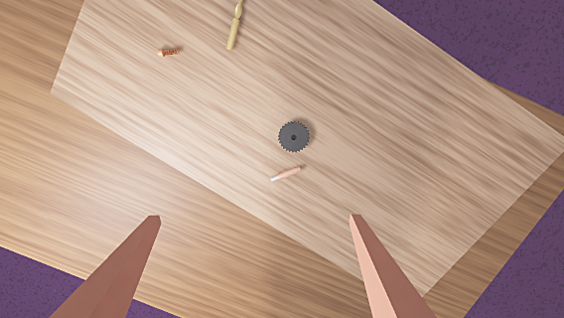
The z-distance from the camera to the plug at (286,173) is 390 mm.
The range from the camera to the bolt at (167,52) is 358 mm.
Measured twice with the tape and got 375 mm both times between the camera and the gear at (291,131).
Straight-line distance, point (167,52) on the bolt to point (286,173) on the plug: 219 mm.
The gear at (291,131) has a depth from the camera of 375 mm.
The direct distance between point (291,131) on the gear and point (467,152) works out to 235 mm.
